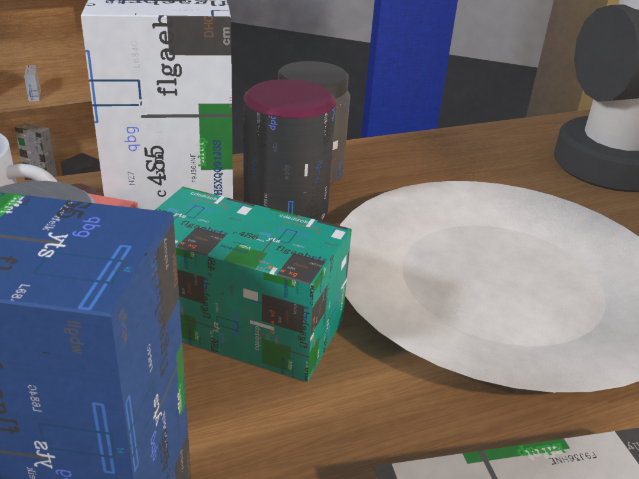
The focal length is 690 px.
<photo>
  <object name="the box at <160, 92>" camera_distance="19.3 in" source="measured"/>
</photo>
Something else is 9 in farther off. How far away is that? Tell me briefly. That would be 28.3 in.
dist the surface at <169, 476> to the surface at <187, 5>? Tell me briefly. Straight line: 13 in.
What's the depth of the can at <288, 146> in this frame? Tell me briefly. That's 21 in.
